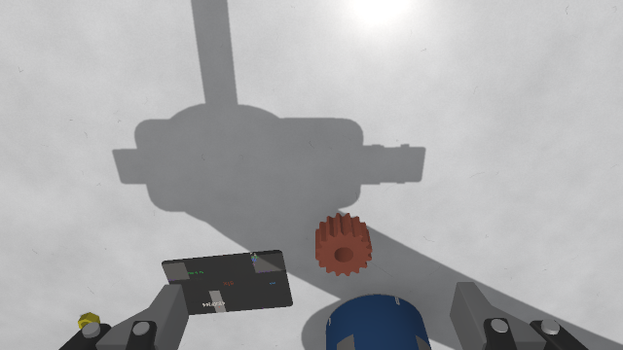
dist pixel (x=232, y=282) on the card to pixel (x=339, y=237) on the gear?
9.5 cm
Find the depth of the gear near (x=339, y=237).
23.6 cm
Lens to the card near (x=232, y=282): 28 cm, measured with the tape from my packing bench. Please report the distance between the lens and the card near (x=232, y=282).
28 cm
